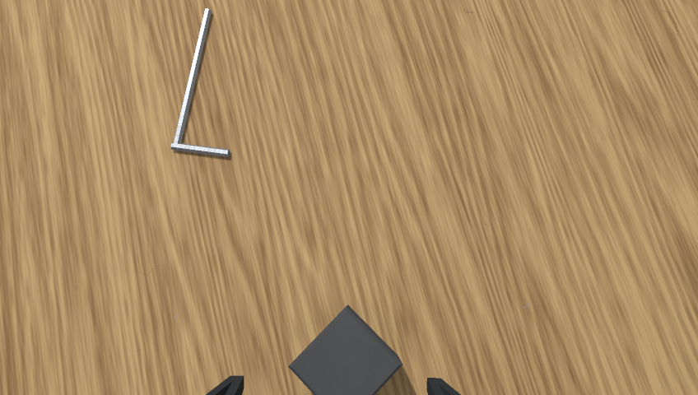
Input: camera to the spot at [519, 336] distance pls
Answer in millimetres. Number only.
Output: 173
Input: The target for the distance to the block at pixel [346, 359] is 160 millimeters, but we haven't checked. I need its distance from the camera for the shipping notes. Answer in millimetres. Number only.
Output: 151
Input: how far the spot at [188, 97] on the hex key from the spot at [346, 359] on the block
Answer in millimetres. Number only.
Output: 129
